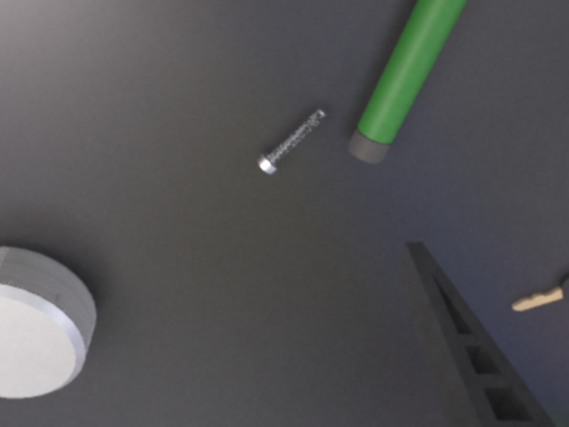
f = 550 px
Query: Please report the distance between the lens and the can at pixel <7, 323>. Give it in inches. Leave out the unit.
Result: 10
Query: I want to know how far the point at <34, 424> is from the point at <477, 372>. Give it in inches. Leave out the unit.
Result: 14
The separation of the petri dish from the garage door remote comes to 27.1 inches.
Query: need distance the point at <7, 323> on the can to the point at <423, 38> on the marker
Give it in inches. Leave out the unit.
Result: 8.8
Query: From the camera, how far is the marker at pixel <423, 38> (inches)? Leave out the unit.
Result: 8.3
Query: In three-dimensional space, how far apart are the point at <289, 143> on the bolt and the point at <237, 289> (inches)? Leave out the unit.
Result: 3.8
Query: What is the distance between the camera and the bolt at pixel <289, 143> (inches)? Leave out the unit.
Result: 9.5
